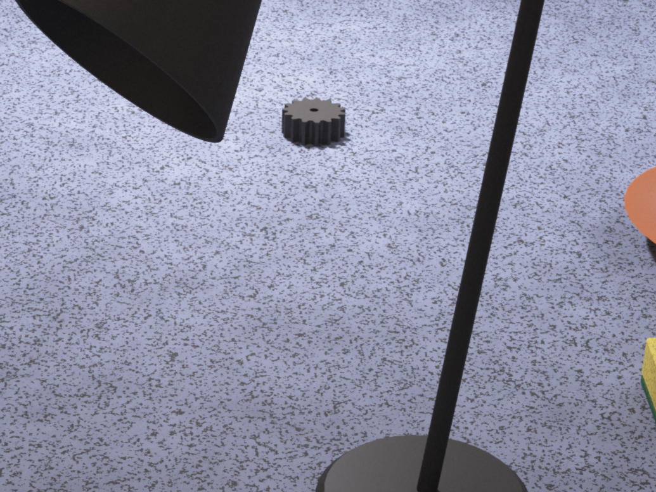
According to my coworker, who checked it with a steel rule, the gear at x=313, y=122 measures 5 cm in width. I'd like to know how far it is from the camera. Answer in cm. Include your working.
Physical size = 5.0 cm (as stated)
Edges: (282, 122), (345, 122)
Size in pixels = 345 - 282 = 63 px
Focal length ≈ 1700 px
Distance from the camera = focal length · physical size / size in pixels = 1700 · 5.0 / 63 = 134.9 cm
